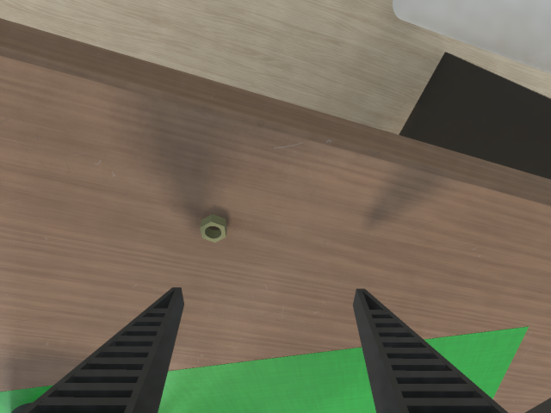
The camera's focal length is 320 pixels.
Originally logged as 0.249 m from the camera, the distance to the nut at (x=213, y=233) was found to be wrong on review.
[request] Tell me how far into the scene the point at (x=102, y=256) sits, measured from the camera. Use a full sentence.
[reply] The point at (x=102, y=256) has a depth from the camera of 0.141 m.
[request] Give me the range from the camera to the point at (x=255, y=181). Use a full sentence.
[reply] The z-distance from the camera to the point at (x=255, y=181) is 0.12 m.
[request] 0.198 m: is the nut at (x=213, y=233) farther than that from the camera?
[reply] No.
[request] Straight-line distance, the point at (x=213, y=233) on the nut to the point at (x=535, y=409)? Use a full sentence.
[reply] A straight line from the point at (x=213, y=233) on the nut to the point at (x=535, y=409) would be 0.583 m long.
